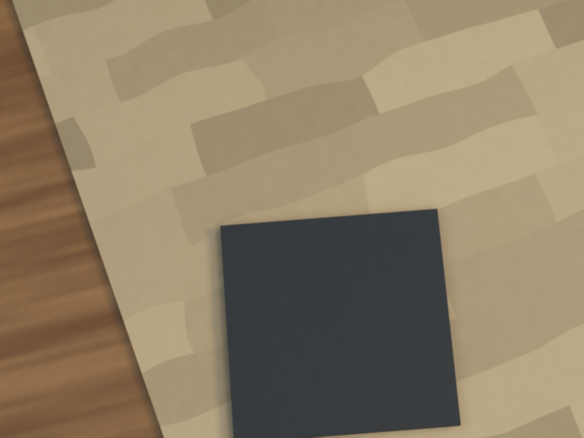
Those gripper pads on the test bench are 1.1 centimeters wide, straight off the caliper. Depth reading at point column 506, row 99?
44.4 centimeters

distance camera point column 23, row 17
45.6 centimeters

